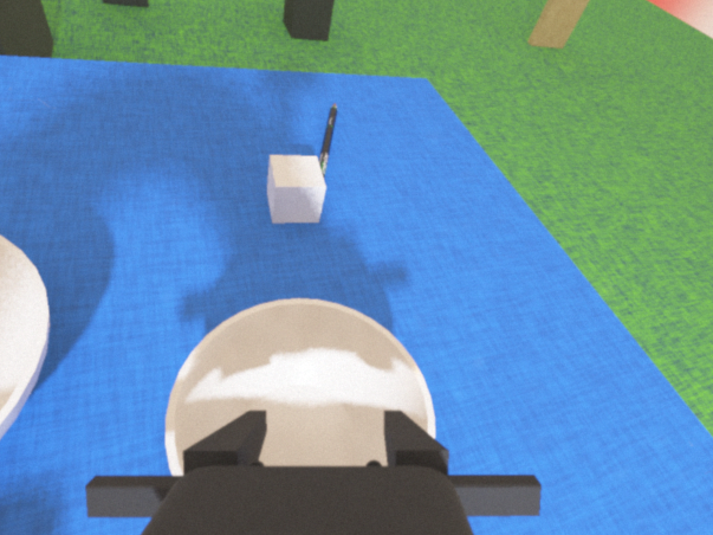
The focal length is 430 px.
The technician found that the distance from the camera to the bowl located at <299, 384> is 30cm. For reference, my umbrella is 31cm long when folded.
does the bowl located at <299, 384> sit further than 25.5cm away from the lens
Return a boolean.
True
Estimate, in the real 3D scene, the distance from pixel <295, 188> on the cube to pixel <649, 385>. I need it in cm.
35.8
